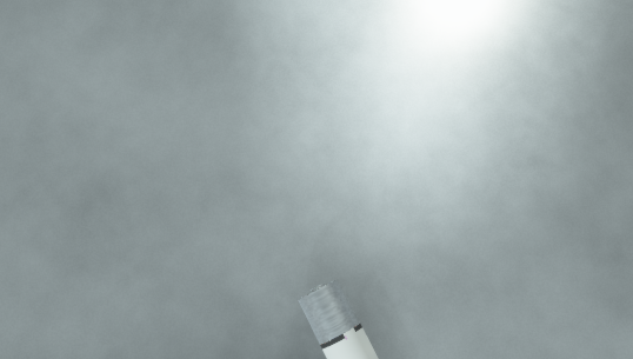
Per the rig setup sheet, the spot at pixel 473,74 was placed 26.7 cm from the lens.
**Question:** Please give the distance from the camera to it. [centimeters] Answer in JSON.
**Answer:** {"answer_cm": 26.7}

